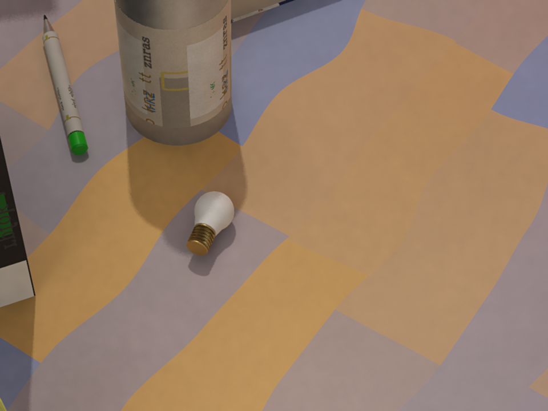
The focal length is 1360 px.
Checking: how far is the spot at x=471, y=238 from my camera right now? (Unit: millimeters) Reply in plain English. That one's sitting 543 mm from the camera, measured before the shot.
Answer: Depth: 543 mm.
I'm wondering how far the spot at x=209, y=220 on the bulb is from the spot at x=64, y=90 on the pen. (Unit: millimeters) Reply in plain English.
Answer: 97 mm
